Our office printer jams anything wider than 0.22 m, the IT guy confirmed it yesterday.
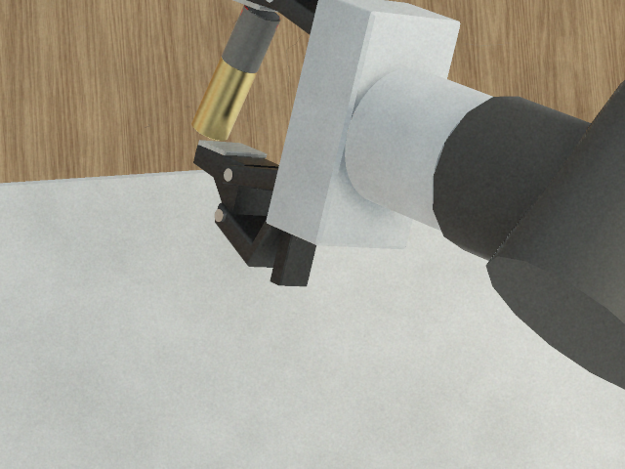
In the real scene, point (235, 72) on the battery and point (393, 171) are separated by 0.105 m, point to point.
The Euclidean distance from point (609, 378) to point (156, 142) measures 1.103 m.
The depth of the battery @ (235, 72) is 1.187 m.
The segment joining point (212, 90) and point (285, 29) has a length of 0.986 m.
